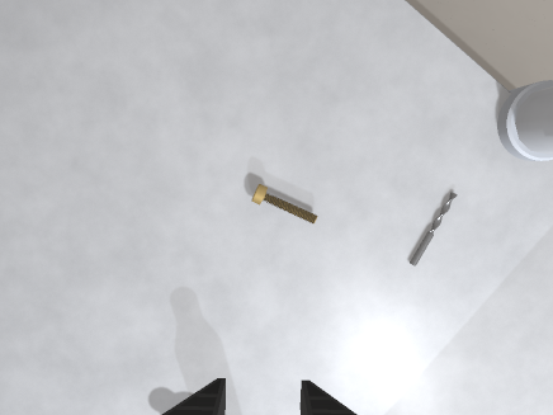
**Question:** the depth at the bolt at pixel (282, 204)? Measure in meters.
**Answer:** 0.432

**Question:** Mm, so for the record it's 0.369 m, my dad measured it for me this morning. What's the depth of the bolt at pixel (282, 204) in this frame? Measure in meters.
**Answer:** 0.369

